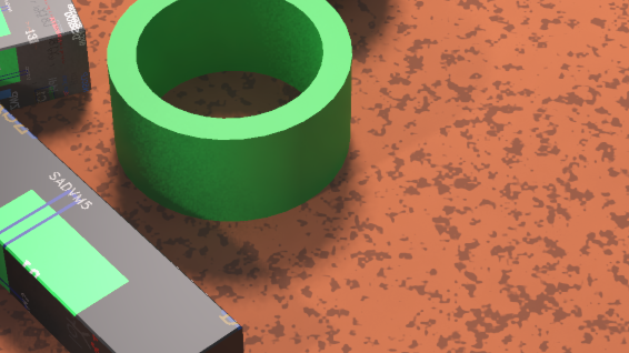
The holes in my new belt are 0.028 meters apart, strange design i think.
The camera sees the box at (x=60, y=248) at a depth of 0.839 meters.
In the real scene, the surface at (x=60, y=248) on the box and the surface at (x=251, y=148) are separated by 0.085 meters, point to point.
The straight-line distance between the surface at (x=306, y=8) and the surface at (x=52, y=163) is 0.125 meters.
